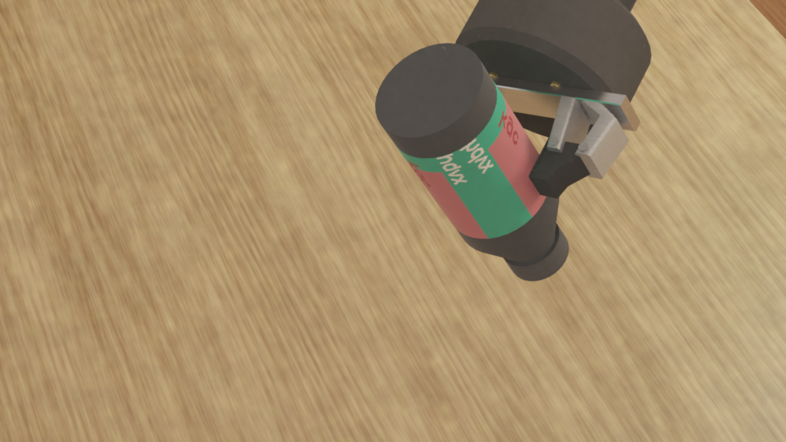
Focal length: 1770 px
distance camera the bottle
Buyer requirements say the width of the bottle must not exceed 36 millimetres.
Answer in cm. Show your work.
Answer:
Real size ≈ 4.9 cm
Edge pixels: (433, 198), (525, 133)
Apparent size = √((525 − 433)² + (198 − 133)²) = 113 px
Depth = focal length × real size / apparent size = 1770 × 4.9 / 113 = 76.8 cm
